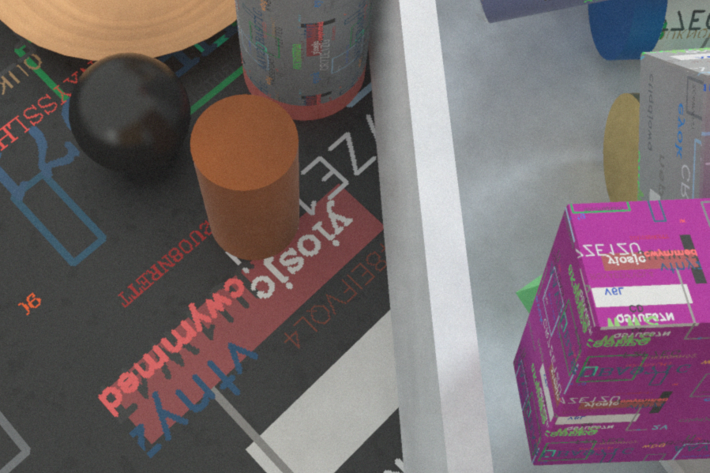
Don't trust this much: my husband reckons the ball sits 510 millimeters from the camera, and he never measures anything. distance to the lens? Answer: The distance between the lens and the ball is 400 millimeters.
